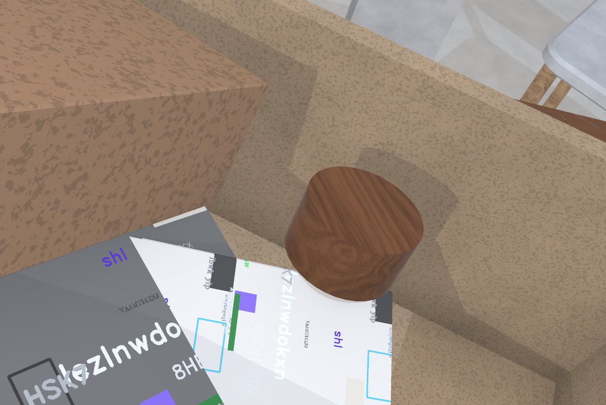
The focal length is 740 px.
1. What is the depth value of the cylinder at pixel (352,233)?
29.6cm.
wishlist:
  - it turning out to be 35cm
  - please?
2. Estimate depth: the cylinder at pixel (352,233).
29.6cm.
